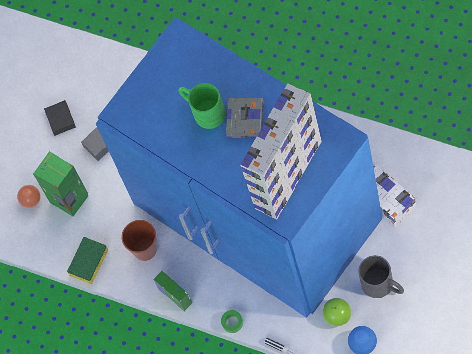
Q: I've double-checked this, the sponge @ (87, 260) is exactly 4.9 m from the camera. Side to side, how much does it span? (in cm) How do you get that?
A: Distance ≈ 490.0 cm (your figure)
Edges: (75, 254), (100, 266)
Size in the image = √((100 - 75)² + (266 - 254)²) = 28 px
Focal length ≈ 2160 px
True size = distance · size in the image / focal length = 490.0 · 28 / 2160 = 6.4 cm
